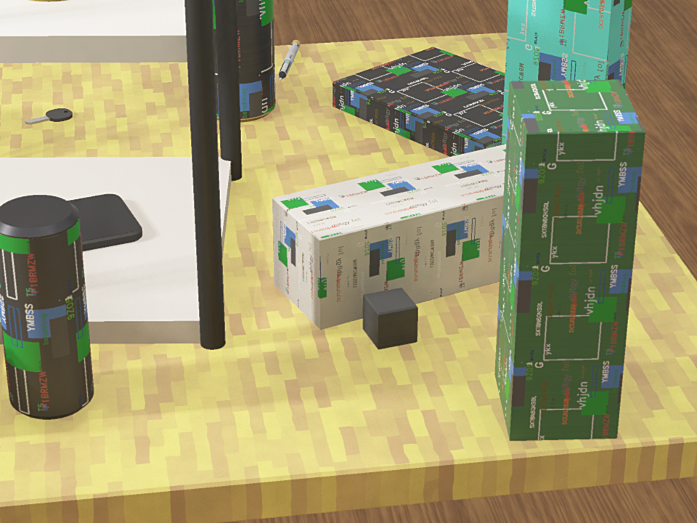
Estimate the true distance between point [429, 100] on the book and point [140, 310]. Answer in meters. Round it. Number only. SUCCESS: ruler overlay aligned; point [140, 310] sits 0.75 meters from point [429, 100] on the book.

0.75

